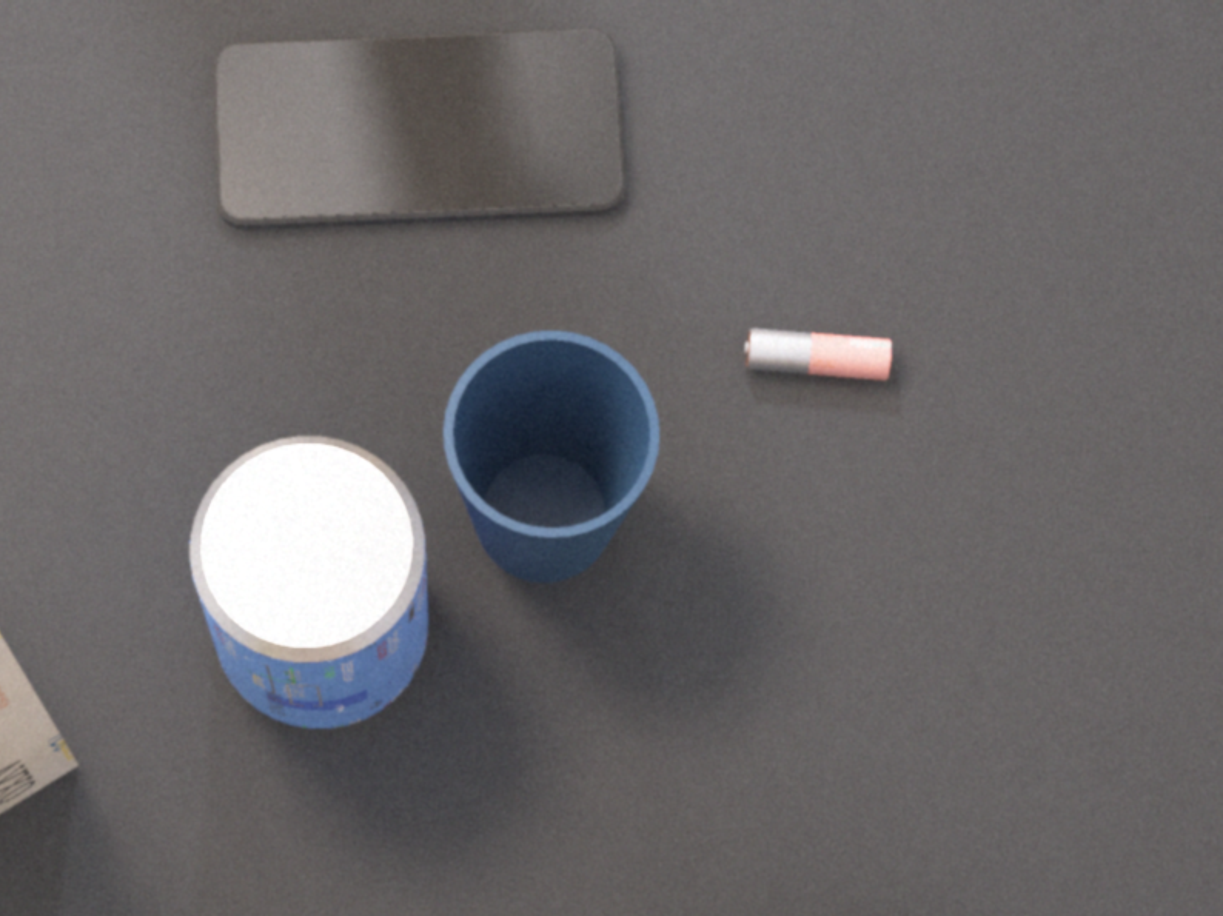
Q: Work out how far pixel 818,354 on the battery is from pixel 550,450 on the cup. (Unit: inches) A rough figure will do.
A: 4
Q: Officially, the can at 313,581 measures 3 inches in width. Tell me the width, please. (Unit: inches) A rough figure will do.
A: 3
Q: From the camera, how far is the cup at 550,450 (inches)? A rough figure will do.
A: 47
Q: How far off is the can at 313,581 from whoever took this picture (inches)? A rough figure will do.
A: 42
